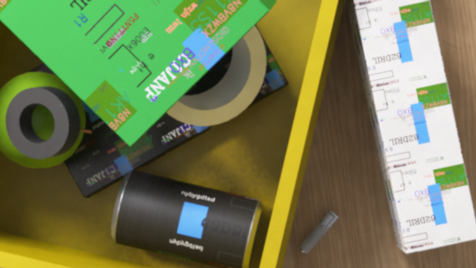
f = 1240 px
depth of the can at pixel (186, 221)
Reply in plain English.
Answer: About 1050 mm from the camera.
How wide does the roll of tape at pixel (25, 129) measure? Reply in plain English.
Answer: It measures about 61 mm.
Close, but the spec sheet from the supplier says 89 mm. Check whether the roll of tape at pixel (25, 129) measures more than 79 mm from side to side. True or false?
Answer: True.
